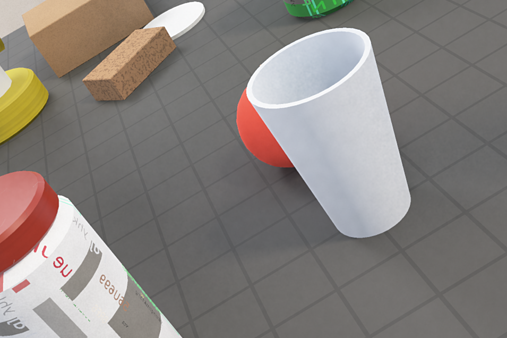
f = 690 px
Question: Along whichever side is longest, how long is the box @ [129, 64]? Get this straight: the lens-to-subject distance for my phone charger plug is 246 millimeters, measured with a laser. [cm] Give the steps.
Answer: Distance ≈ 70.8 cm
Opposite edges: (94, 98), (166, 30)
Apparent size = √((166 − 94)² + (98 − 30)²) = 99 px
True size = distance × apparent size / focal length = 70.8 × 99 / 690 = 10.2 cm
